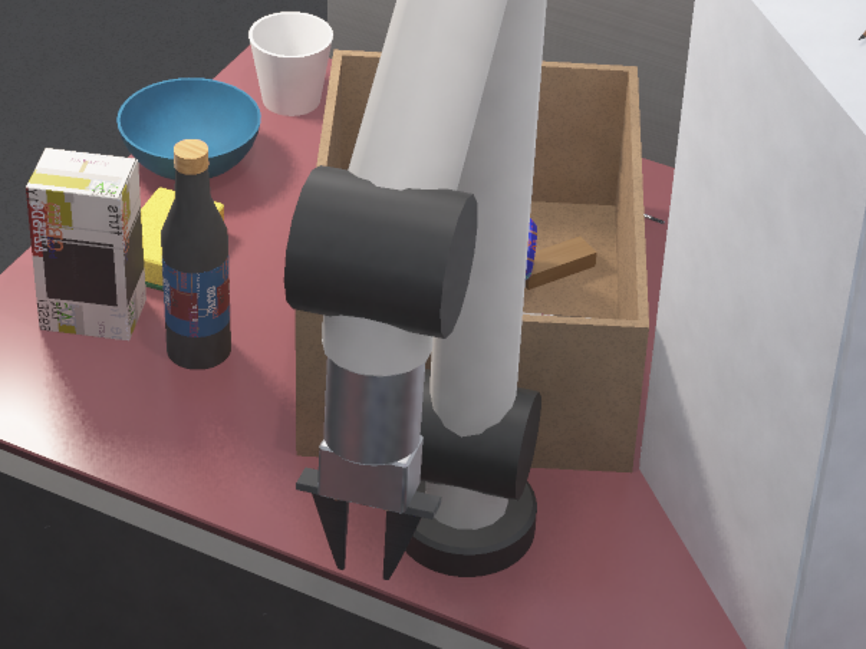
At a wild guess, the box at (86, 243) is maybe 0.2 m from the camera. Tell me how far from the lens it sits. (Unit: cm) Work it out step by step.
True span ≈ 17.9 cm
Endpoints: (80, 152), (91, 335)
Span in the image = √((91 − 80)² + (335 − 152)²) = 183 px
Focal length ≈ 2270 px
Distance from the camera = focal length × true span ÷ span in the image = 2270 × 17.9 ÷ 183 = 222.0 cm
